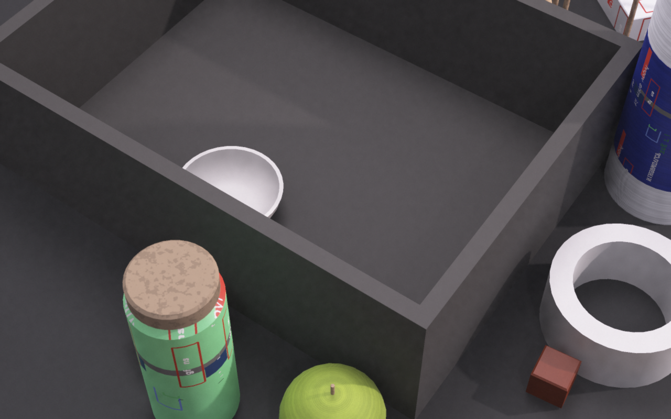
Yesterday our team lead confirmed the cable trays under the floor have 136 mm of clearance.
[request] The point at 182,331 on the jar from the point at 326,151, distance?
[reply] 298 mm
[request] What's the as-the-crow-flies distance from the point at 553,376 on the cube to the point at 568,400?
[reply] 31 mm
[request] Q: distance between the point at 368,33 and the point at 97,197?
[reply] 293 mm
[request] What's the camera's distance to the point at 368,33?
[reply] 963 mm
